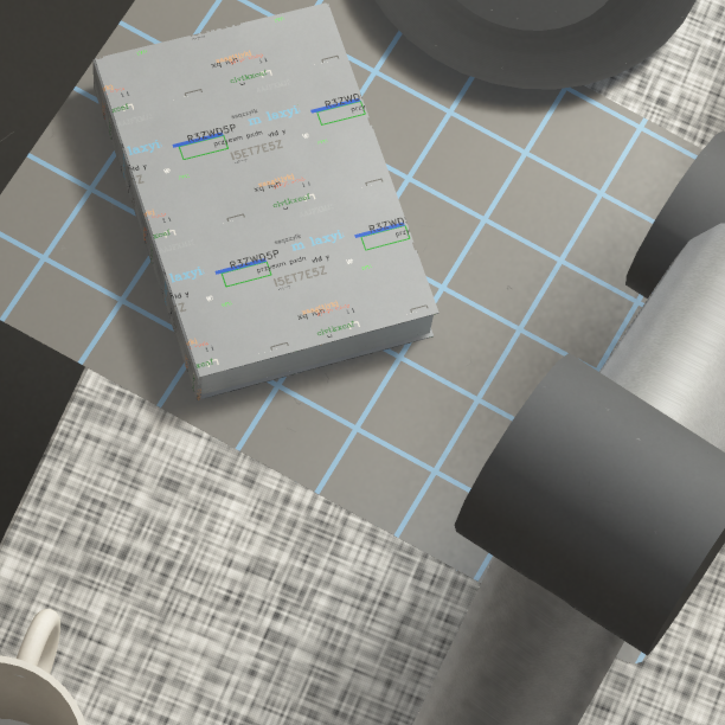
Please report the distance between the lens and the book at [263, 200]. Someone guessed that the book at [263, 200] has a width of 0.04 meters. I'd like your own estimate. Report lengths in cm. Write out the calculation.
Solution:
True size ≈ 12.3 cm
Edge pixels: (144, 237), (382, 158)
Size in the image = √((382 − 144)² + (237 − 158)²) = 251 px
Focal length ≈ 3220 px
Depth = focal length × true size / size in the image = 3220 × 12.3 / 251 = 157.8 cm
